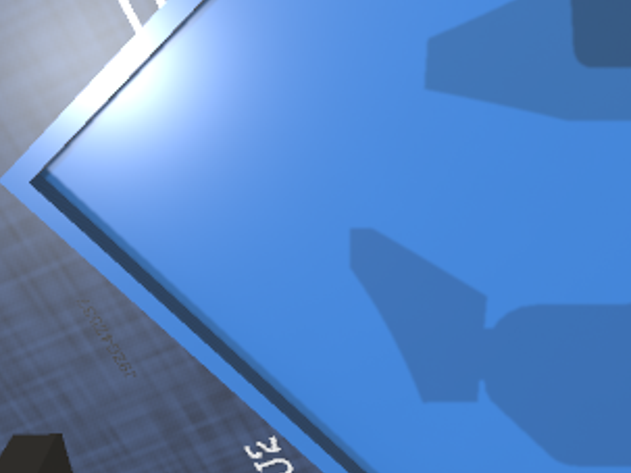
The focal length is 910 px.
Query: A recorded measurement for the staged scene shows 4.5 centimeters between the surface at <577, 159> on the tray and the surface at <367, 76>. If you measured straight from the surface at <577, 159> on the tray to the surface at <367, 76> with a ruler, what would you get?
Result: It comes to 4.5 centimeters.
